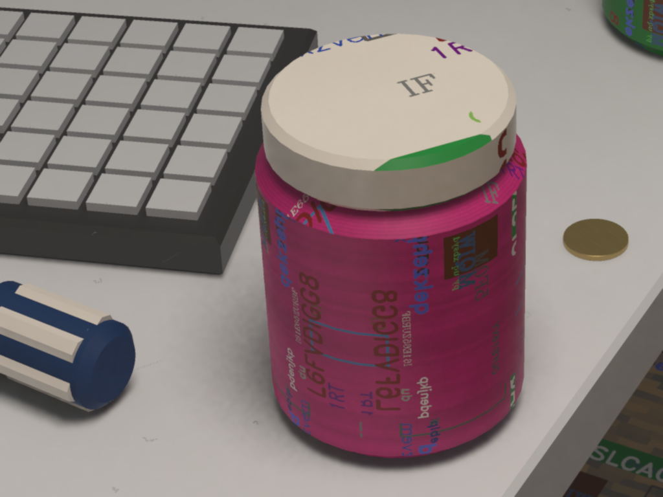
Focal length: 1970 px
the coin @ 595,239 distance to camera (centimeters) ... 59.7
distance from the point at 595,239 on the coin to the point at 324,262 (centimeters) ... 13.9
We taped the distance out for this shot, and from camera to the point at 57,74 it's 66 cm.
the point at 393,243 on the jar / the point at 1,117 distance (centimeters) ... 20.9
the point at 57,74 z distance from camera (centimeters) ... 66
